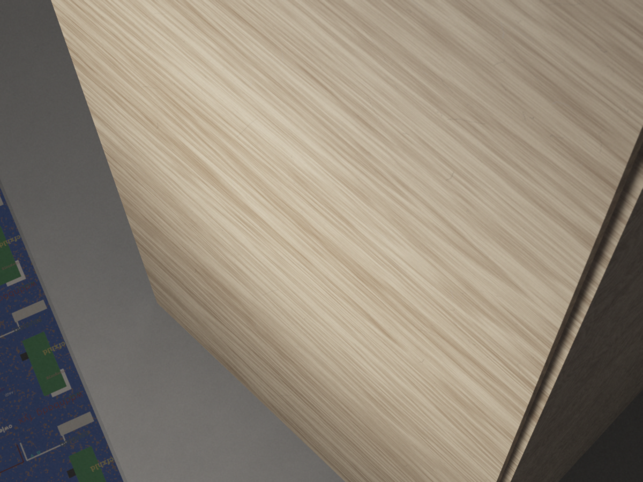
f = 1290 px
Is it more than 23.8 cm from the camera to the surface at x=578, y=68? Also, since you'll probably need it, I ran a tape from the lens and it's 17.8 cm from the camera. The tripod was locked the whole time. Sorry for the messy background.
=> no
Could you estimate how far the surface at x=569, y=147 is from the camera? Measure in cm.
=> 19.5 cm
